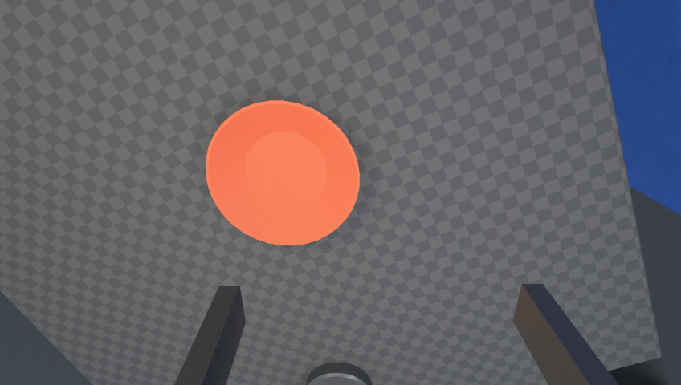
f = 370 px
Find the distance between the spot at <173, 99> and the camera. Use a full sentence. Relative to the camera, the spot at <173, 99> sits at a depth of 359 mm.
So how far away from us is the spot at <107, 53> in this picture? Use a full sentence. The distance between the lens and the spot at <107, 53> is 345 mm.
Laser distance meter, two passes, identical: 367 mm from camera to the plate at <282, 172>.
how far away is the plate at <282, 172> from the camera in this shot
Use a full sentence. Relative to the camera, the plate at <282, 172> sits at a depth of 367 mm.
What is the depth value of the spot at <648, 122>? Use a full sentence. The z-distance from the camera to the spot at <648, 122> is 611 mm.
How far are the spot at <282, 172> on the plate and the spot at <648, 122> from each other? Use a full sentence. The direct distance between the spot at <282, 172> on the plate and the spot at <648, 122> works out to 623 mm.
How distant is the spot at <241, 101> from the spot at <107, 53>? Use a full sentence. The segment joining the spot at <107, 53> and the spot at <241, 101> has a length of 125 mm.
